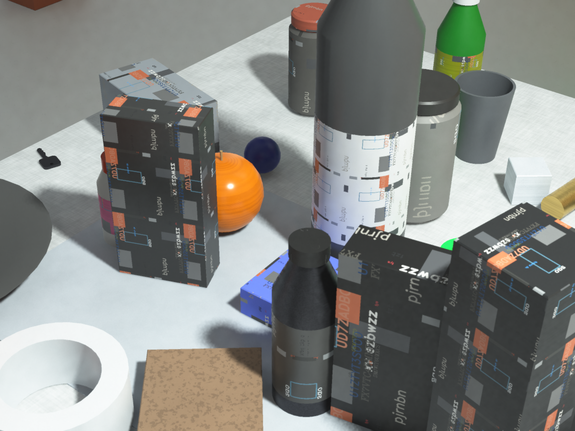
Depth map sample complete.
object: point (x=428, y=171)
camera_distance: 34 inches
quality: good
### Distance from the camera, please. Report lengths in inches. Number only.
34

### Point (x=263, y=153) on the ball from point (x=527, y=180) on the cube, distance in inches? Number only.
10.7

